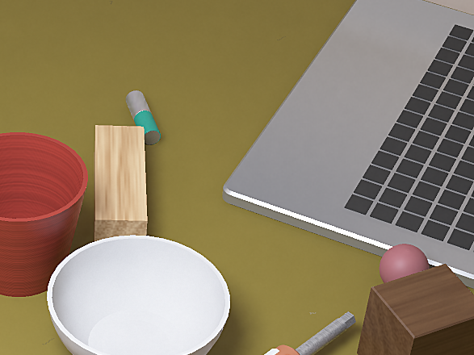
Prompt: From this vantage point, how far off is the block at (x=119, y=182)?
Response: About 40.6 in

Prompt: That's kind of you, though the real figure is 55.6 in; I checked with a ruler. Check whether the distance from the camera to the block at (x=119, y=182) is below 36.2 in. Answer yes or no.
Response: No

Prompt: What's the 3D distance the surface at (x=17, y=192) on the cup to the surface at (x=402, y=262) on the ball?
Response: About 14.1 in

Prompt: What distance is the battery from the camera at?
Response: About 60 in

